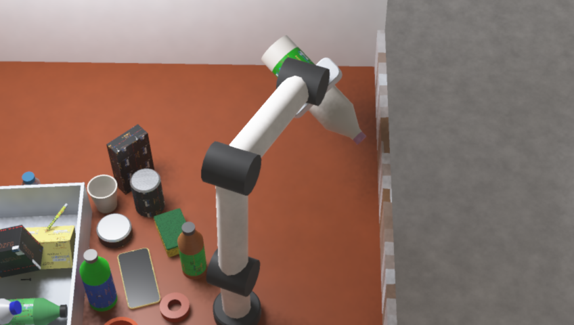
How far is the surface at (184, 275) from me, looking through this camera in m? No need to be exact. 2.4
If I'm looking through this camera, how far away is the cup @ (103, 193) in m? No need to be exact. 2.6
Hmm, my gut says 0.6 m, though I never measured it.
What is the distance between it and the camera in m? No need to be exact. 2.6
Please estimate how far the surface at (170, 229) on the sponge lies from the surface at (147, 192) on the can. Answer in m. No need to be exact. 0.1
